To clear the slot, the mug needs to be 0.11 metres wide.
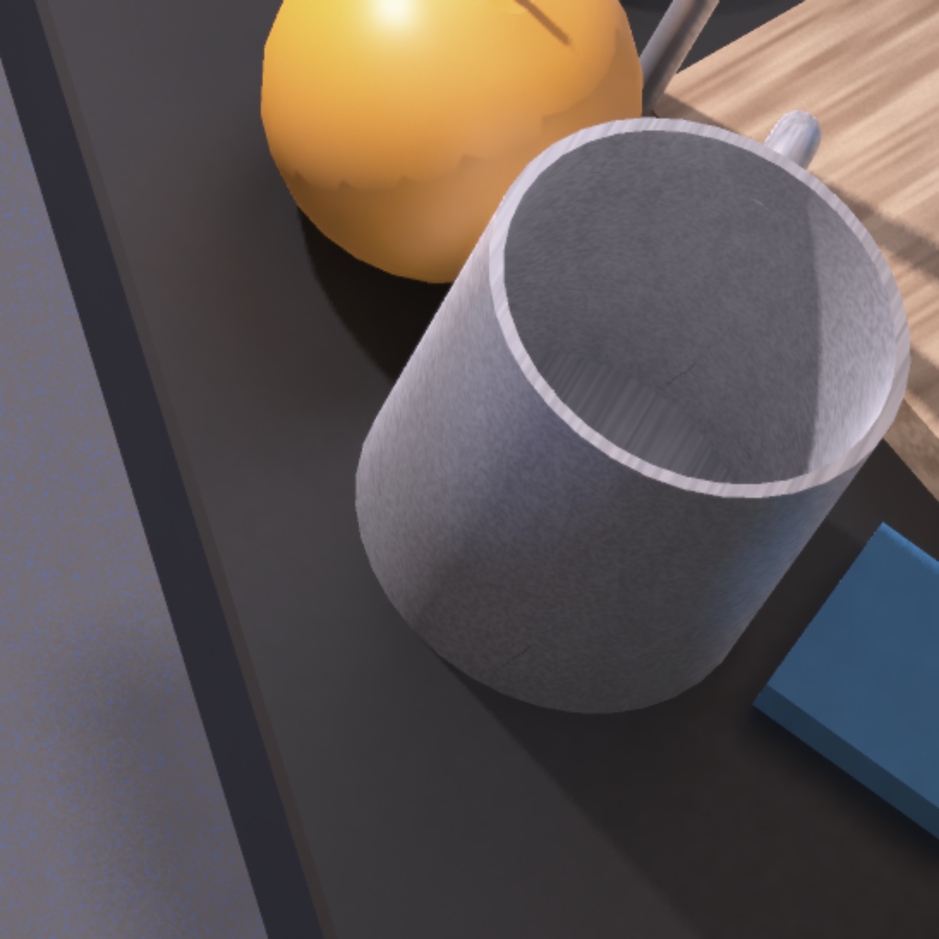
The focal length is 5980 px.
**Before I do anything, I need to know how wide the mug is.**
Approximately 0.09 metres.

